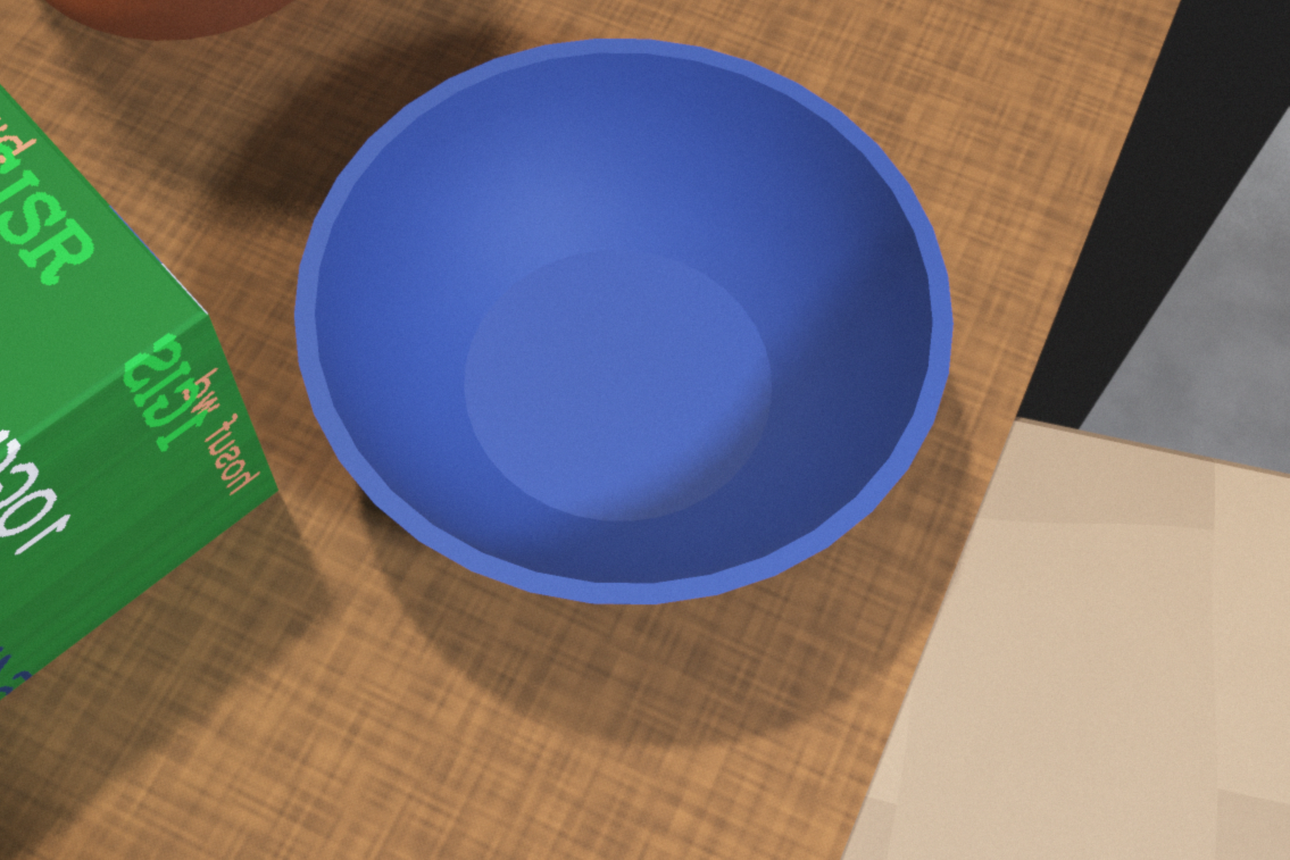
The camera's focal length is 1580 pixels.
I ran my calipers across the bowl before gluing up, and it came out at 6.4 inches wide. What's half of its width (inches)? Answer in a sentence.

Going by the figure you gave, it's 3.2 inches.

